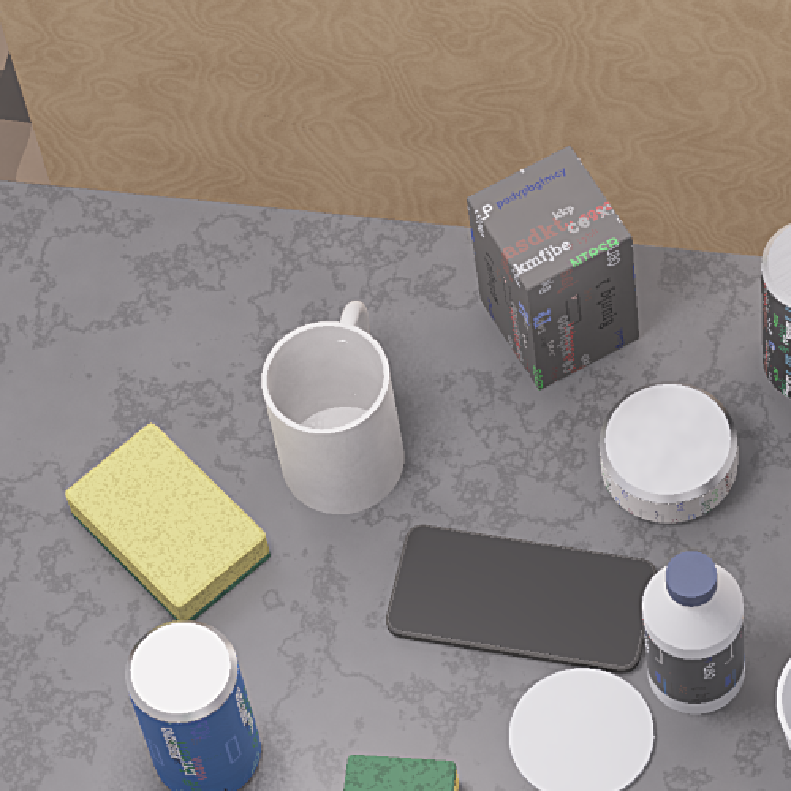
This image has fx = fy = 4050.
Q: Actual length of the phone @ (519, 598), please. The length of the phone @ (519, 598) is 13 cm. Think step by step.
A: True size = 13.0 cm (your figure)
No estimate is needed, so the answer is 13.0 cm.
